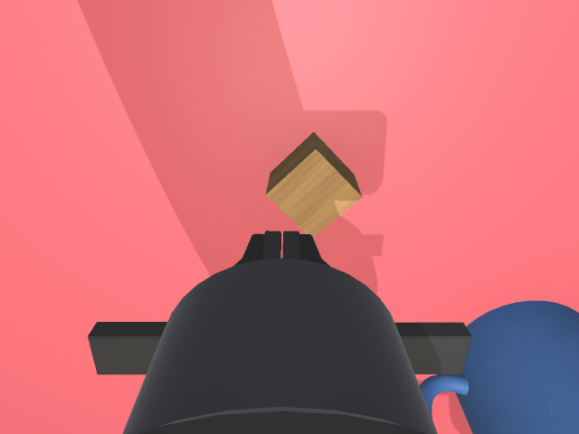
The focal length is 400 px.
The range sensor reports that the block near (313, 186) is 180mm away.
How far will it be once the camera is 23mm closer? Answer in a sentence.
It works out to 157mm.
